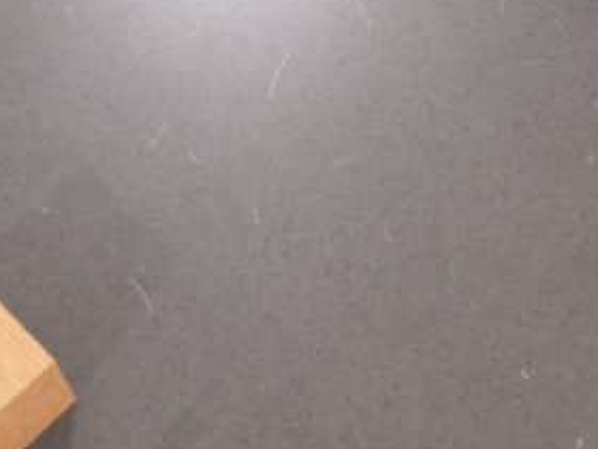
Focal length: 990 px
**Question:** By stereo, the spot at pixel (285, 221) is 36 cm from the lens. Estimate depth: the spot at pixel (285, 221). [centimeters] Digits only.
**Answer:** 36

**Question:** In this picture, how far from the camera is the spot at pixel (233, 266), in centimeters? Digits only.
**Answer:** 35.2

